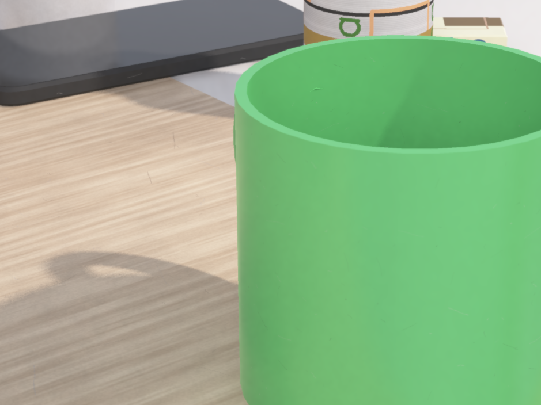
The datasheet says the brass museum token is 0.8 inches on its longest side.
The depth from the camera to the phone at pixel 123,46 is 26.7 inches.
